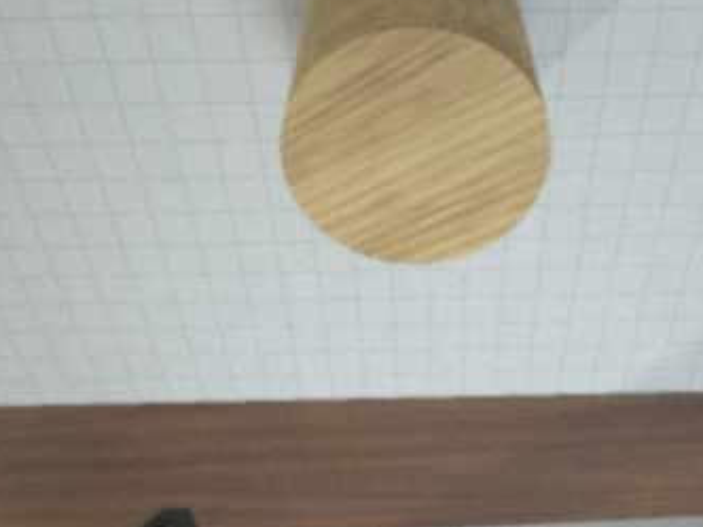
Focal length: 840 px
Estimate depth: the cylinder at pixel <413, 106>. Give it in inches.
The cylinder at pixel <413, 106> sits about 6.3in away.
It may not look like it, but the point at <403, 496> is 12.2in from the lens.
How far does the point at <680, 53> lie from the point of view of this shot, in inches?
7.7in.
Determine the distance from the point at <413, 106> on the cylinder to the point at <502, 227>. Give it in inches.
Straight line: 1.3in.
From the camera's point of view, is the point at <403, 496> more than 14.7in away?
No.
